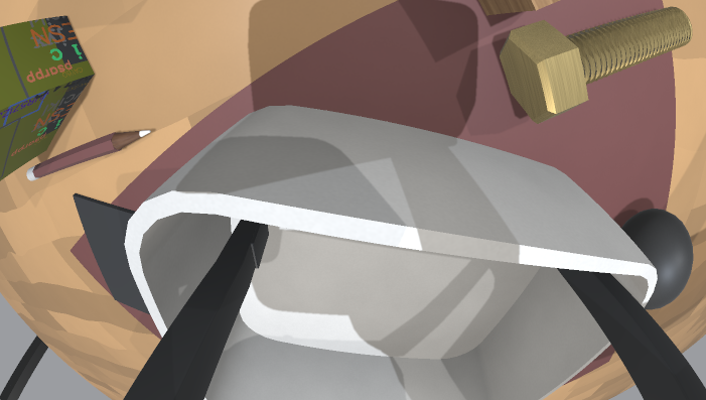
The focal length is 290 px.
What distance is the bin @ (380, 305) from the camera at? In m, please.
It's 0.129 m away.
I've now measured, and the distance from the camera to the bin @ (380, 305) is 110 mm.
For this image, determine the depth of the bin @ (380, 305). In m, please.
According to the information above, 0.11 m.
